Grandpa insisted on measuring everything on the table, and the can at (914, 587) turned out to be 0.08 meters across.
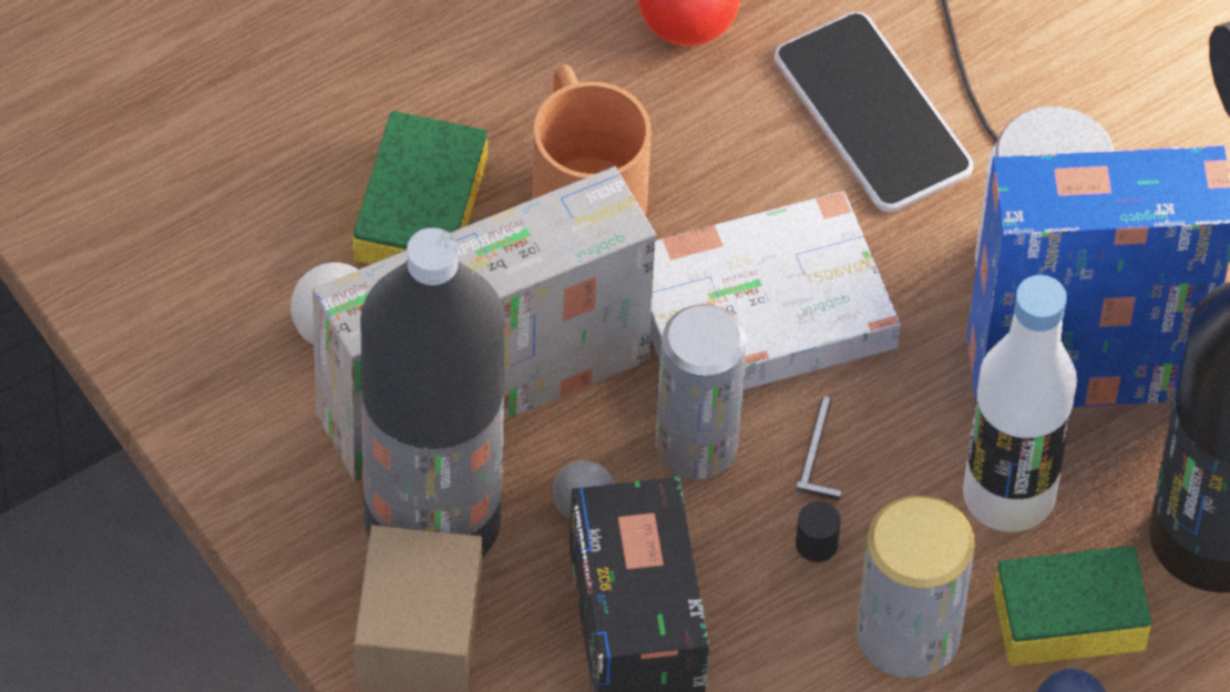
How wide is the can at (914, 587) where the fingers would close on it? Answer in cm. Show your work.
Real size ~ 8.0 cm (given)
Answer: 8.0 cm
